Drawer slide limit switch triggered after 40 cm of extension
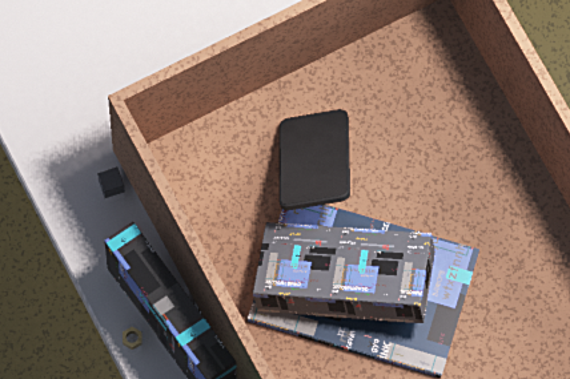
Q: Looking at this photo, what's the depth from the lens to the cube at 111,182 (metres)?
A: 4.05 m
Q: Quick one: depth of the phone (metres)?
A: 4.02 m
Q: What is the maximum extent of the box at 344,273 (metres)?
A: 0.18 m
